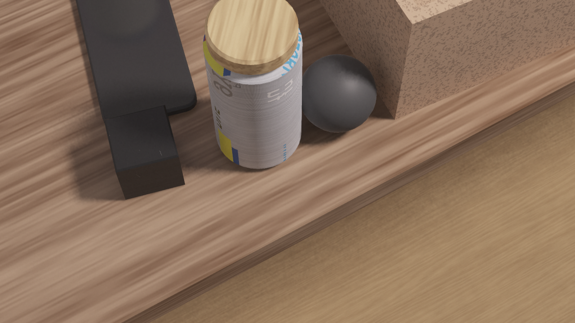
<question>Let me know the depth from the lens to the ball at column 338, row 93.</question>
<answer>65.4 cm</answer>
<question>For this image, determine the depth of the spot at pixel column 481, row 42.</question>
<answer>66.5 cm</answer>
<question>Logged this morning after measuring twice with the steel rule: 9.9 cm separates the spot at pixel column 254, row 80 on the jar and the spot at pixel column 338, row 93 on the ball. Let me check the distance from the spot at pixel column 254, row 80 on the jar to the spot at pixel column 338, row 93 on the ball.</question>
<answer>9.9 cm</answer>
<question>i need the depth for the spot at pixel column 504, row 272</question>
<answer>172.6 cm</answer>
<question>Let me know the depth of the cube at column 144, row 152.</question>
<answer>68.2 cm</answer>
